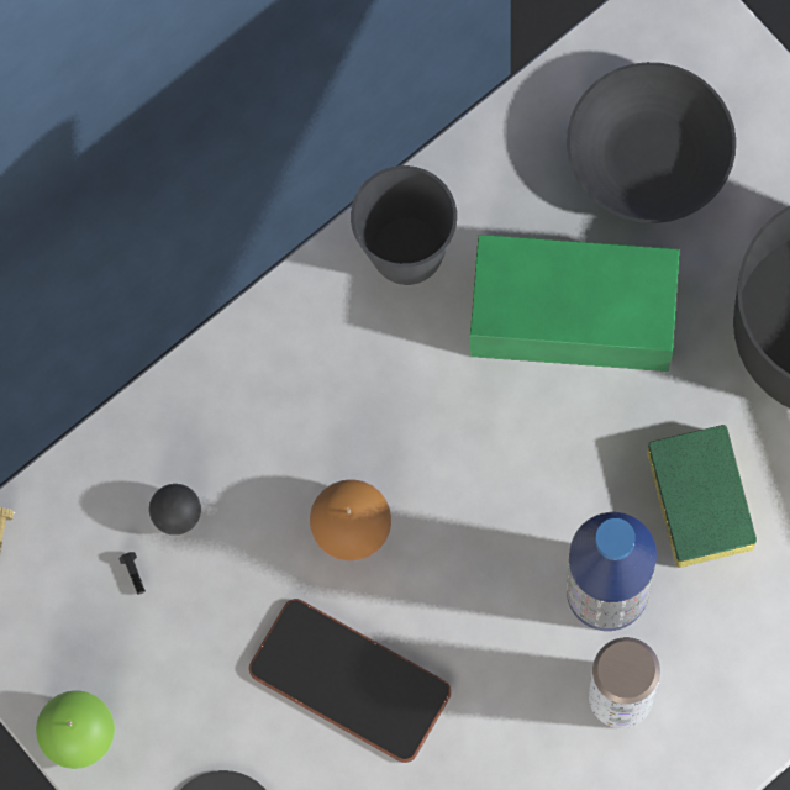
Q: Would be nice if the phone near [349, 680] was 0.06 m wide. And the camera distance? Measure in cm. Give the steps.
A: Real size ≈ 7.3 cm
Opposite edges: (327, 719), (372, 641)
Apparent size = √((372 - 327)² + (719 - 641)²) = 90 px
Focal length ≈ 3270 px
Distance from the camera = focal length · real size / apparent size = 3270 · 7.3 / 90 = 265.2 cm
